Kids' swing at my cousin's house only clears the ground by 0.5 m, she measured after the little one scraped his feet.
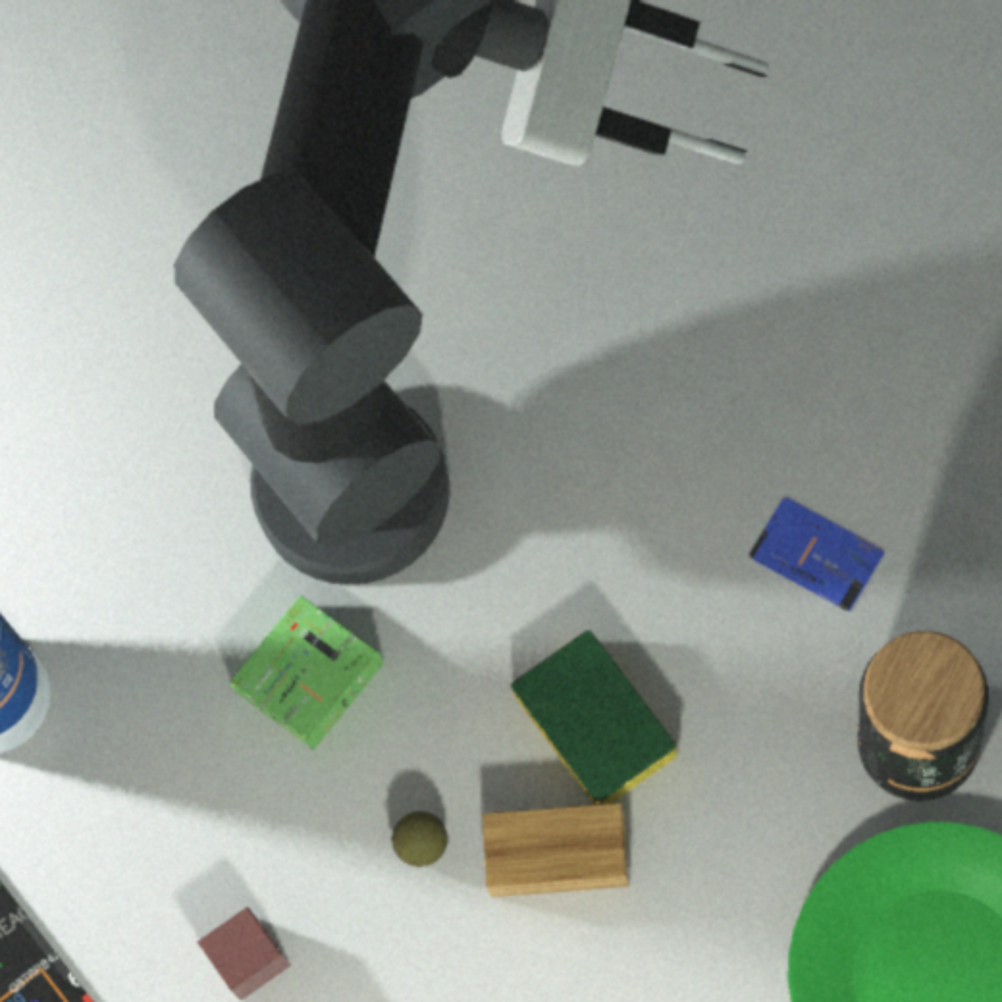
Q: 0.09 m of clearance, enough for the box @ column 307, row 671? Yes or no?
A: Yes
